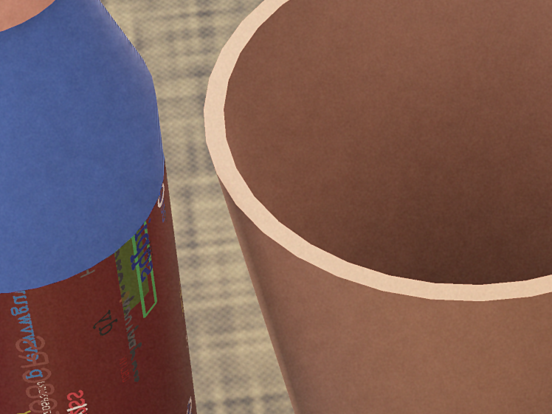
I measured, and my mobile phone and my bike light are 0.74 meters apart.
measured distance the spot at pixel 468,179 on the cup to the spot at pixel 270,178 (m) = 0.04
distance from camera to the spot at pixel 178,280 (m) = 0.33
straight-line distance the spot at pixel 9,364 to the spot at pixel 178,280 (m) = 0.03
